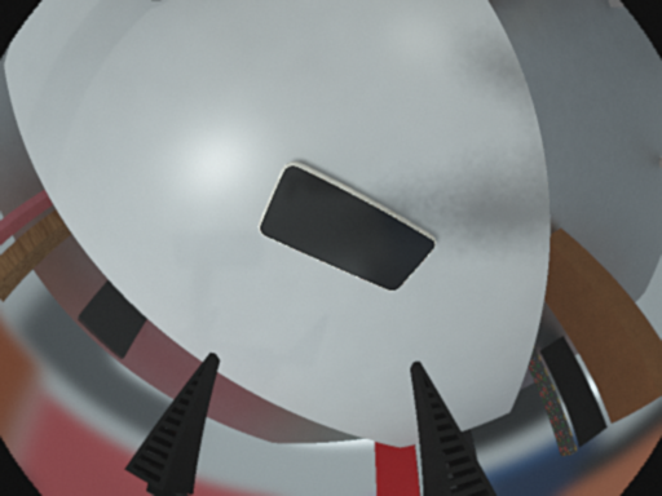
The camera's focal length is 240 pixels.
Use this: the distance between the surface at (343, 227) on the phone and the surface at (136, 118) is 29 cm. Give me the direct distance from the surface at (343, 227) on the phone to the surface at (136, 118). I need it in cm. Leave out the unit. 29
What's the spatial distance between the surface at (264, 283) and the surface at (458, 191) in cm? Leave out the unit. 27.2
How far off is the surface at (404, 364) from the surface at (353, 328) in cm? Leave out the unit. 17.5
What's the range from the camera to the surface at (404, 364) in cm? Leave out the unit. 43.3
